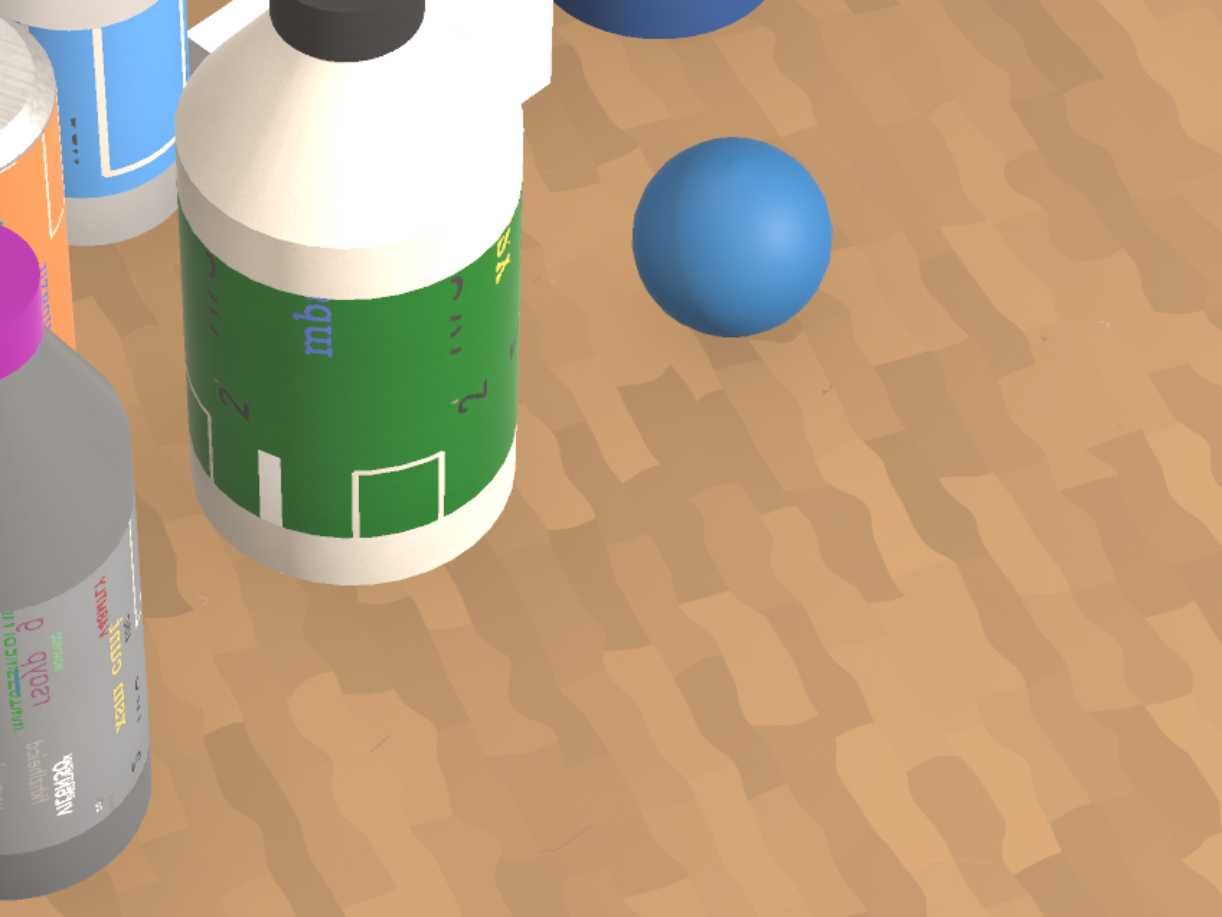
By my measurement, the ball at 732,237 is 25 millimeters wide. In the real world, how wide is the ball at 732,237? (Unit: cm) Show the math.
Actual size = 2.5 cm, as given
No estimate is needed, so the answer is 2.5 cm.
